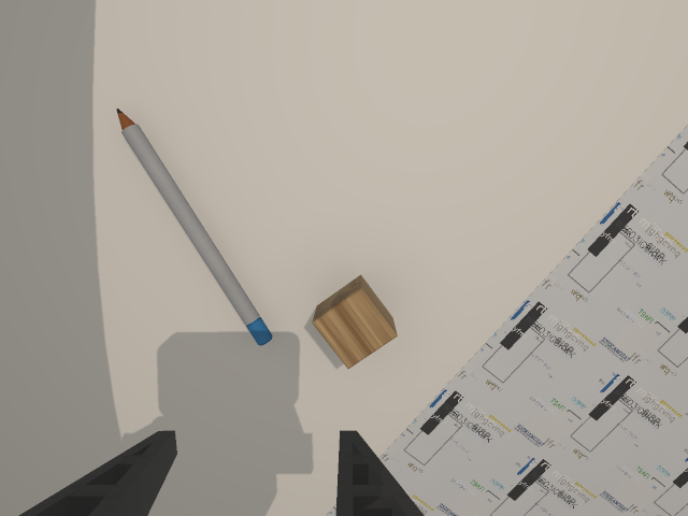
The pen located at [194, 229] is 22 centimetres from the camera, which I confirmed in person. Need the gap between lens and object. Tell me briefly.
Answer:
It's 22 centimetres.
